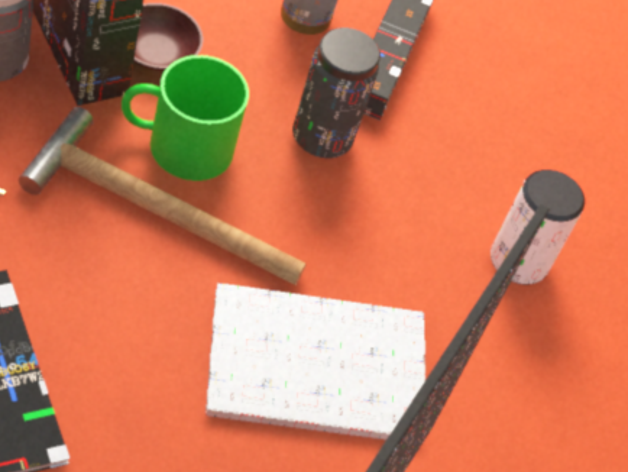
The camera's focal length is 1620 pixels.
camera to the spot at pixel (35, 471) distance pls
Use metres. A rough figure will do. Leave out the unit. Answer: 1.5
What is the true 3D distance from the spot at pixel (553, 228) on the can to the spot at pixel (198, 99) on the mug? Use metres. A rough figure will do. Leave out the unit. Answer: 0.4
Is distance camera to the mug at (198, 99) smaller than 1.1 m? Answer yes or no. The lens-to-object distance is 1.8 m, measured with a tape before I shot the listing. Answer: no
